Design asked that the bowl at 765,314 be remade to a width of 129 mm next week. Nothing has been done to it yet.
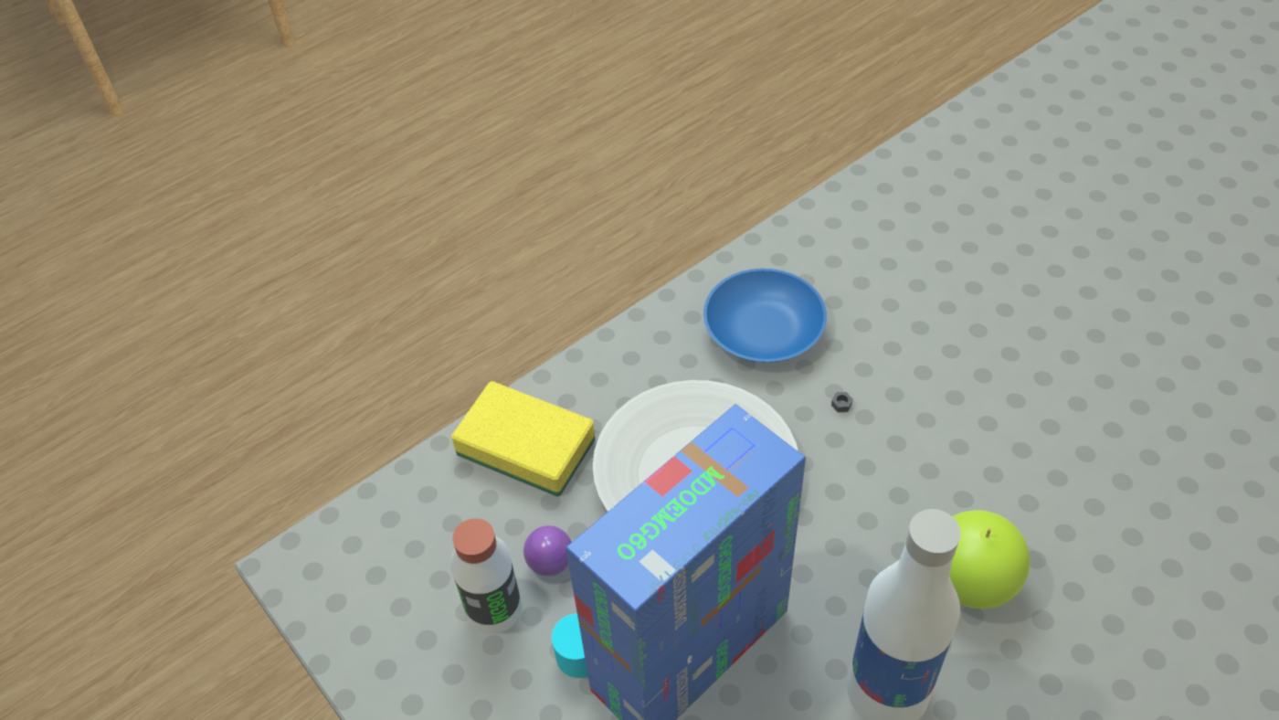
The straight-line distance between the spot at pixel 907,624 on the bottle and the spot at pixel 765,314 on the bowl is 421 mm.
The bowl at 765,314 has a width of 112 mm.
